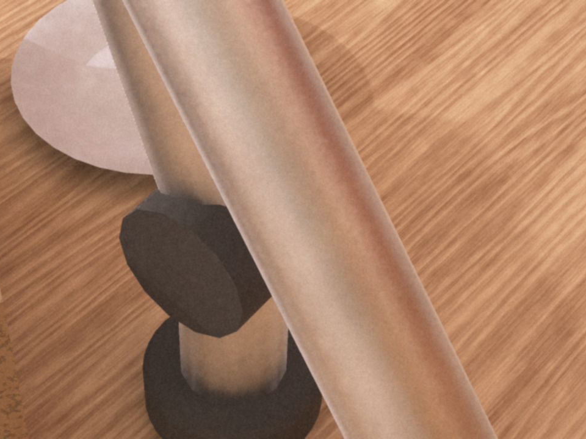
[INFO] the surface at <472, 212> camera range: 95.6 cm
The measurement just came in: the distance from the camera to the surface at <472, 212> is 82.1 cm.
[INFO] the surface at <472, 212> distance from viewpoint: 82.1 cm
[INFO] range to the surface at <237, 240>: 58.8 cm
